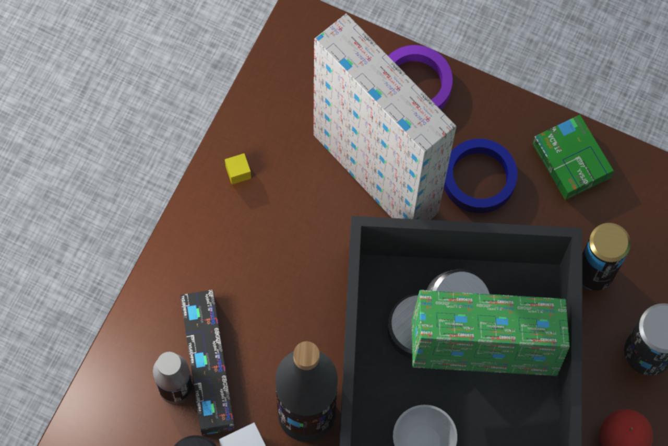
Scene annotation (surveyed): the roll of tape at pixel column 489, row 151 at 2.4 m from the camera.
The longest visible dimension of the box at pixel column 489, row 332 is 0.19 m.
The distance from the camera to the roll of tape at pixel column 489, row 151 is 2.4 m.
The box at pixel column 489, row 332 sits 2.17 m from the camera.
